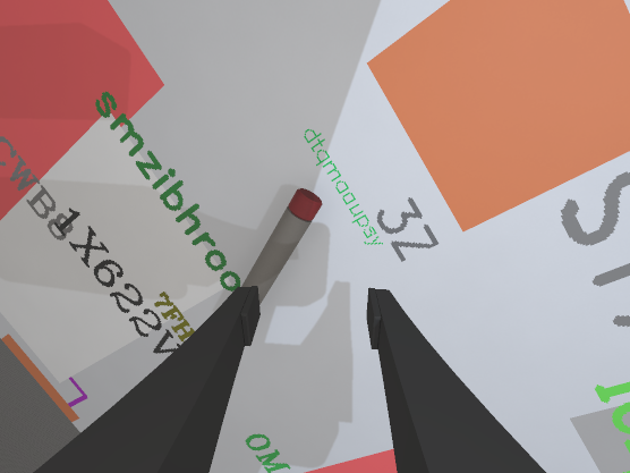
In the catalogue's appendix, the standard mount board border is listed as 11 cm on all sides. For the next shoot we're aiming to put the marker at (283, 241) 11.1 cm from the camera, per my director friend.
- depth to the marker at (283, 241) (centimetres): 14.2
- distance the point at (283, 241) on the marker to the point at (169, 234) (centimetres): 7
